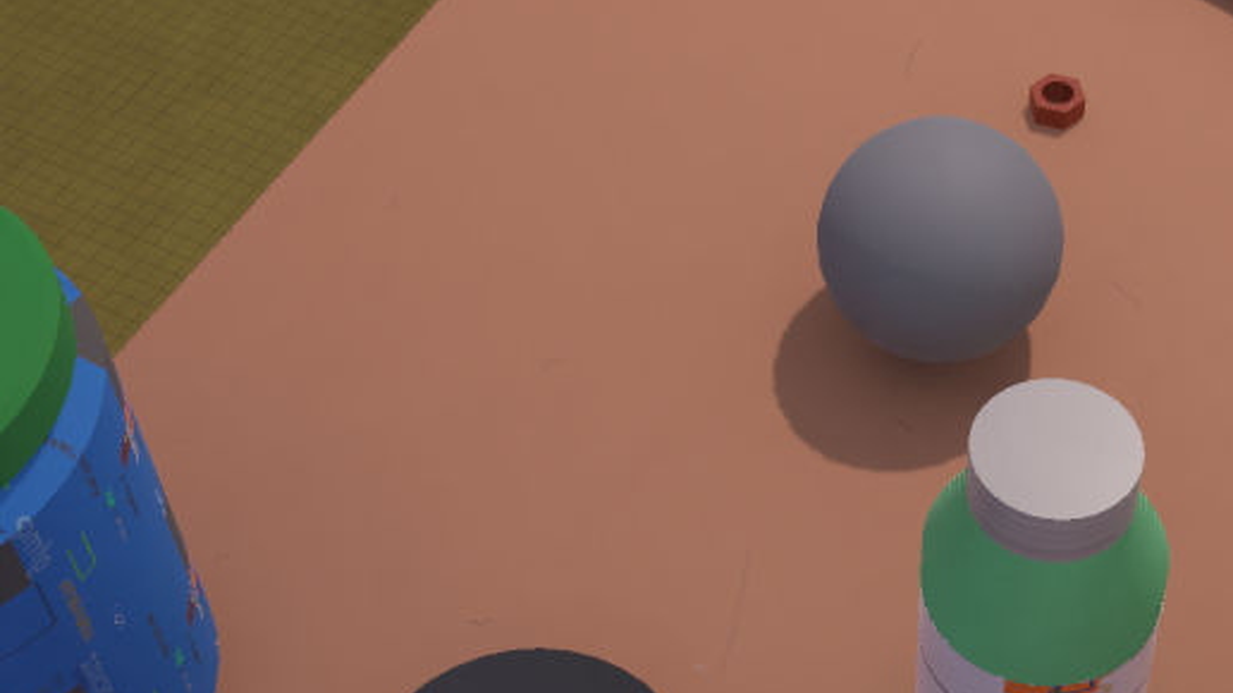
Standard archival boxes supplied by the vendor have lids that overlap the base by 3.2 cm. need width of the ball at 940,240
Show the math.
Distance from the camera ≈ 50.2 cm
Opposite edges: (818, 240), (1062, 240)
Size in pixels = 1062 - 818 = 244 px
Focal length ≈ 2240 px
Actual size = distance from the camera * size in pixels / focal length = 50.2 * 244 / 2240 = 5.5 cm
